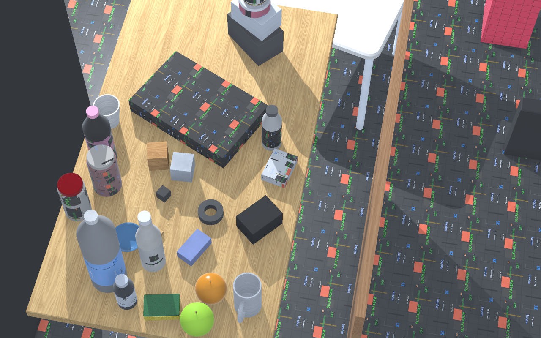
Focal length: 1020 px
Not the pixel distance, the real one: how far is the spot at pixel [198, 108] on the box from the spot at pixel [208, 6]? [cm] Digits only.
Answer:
40
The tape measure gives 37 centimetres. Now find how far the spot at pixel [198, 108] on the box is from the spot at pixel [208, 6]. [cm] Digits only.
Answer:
37
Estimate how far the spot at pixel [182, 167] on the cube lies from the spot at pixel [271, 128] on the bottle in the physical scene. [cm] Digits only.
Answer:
23
